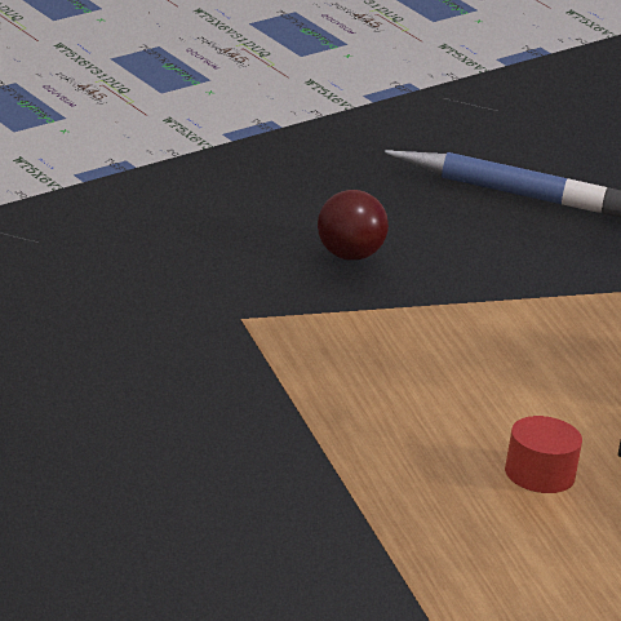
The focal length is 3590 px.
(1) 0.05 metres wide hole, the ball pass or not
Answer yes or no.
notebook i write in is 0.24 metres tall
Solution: yes
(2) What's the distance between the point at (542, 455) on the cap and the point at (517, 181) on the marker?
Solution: It's about 0.32 metres.
